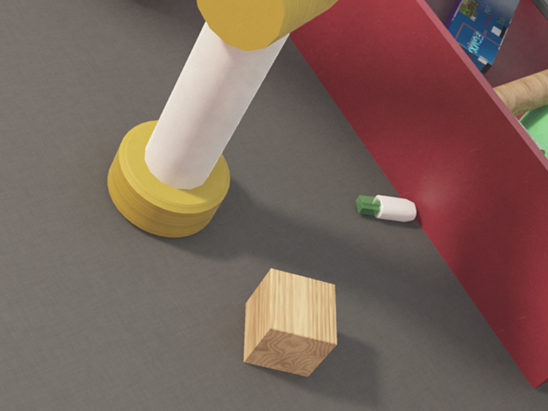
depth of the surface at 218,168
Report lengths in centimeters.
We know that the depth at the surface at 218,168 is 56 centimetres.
56 centimetres.

